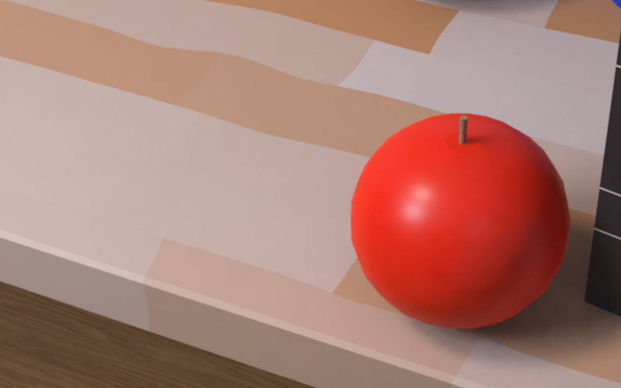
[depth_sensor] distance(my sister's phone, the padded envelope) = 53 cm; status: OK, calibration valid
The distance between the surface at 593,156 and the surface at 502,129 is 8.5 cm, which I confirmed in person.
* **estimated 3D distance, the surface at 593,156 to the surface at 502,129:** 8.5 cm
